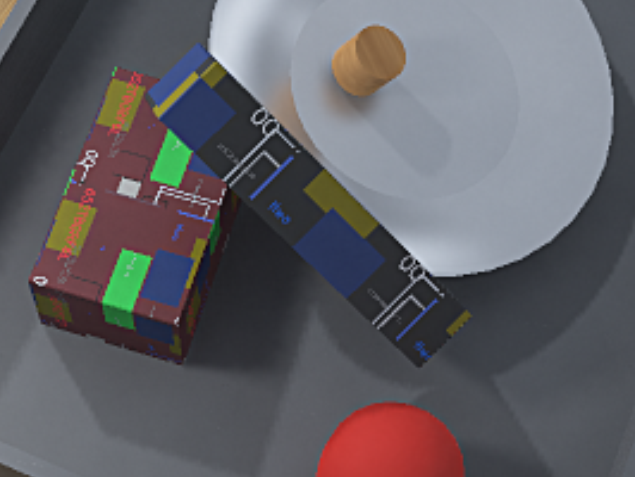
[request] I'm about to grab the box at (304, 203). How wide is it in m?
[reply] 0.037 metres
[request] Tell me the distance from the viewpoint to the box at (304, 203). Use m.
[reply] 0.814 metres
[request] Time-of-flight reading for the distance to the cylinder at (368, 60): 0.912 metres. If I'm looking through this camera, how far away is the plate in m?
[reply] 0.958 metres
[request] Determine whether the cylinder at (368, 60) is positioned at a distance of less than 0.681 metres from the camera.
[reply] No
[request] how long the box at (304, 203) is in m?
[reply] 0.197 metres
